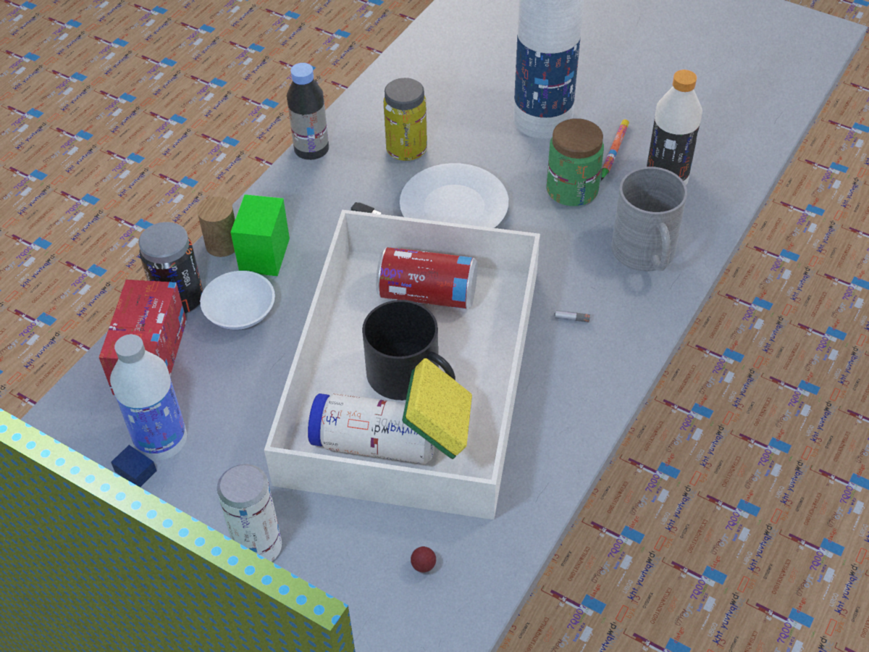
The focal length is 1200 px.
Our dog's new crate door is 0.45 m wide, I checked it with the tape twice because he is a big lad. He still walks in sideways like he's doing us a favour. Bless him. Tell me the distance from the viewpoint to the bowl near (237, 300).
1.57 m
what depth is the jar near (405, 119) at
1.67 m
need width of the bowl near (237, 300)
0.09 m
